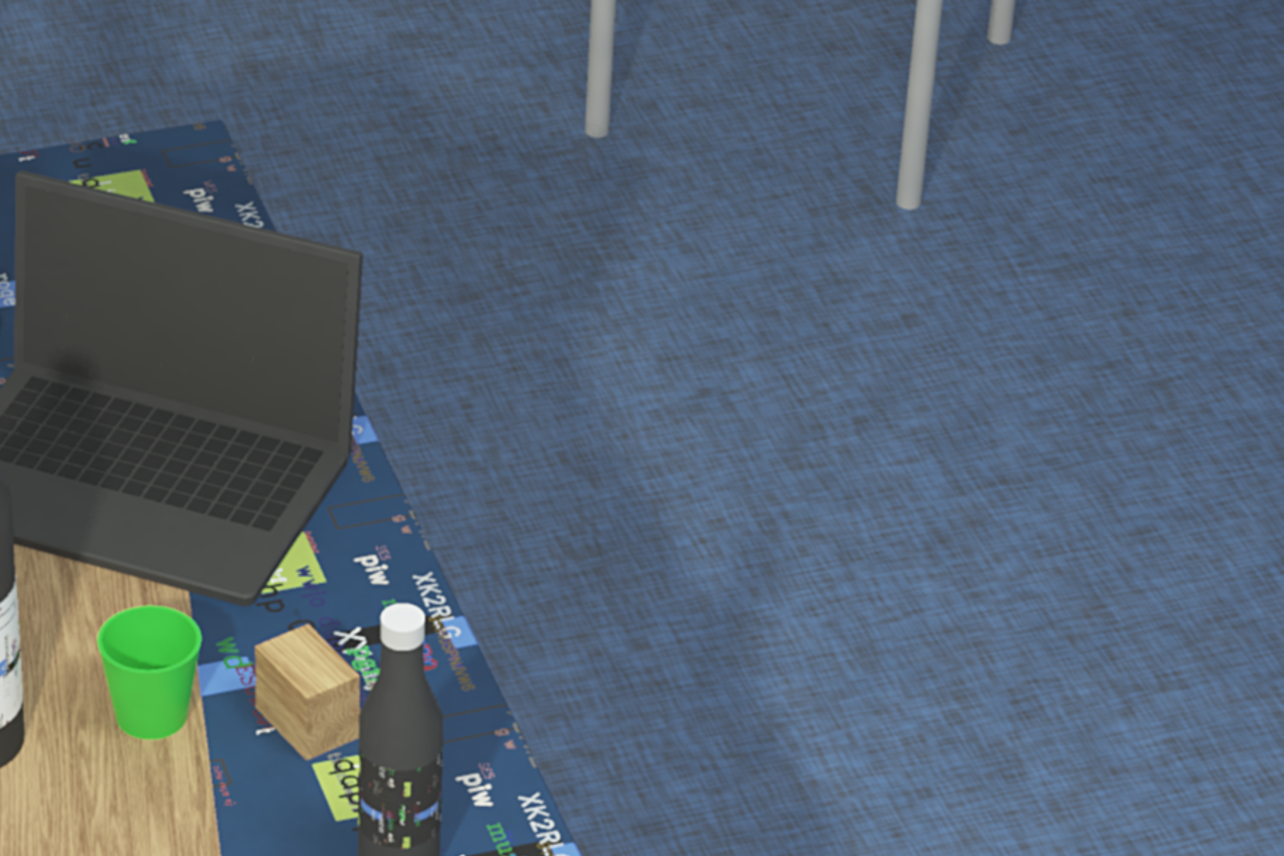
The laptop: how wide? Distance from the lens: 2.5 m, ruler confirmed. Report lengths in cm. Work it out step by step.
Depth ≈ 250.0 cm (given)
Edges: (15, 360), (351, 440)
Span in the image = sqrt((351 - 15)^2 + (440 - 360)^2) = 345 px
Focal length ≈ 4210 px
Real span = depth * span in the image / focal length = 250.0 * 345 / 4210 = 20.5 cm
